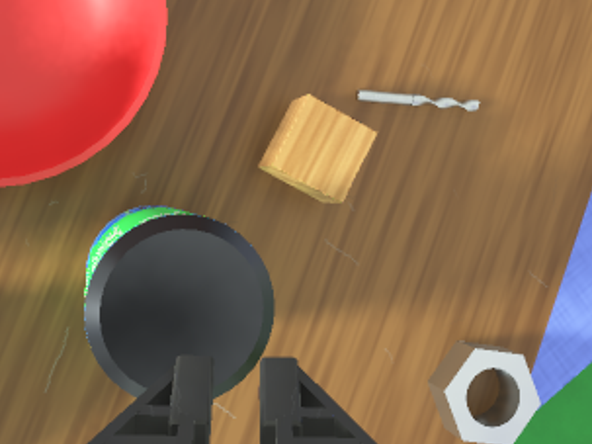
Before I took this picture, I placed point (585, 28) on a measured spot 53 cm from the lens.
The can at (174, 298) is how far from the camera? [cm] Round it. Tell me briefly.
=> The depth of the can at (174, 298) is 32 cm.
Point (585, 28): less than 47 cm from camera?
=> no
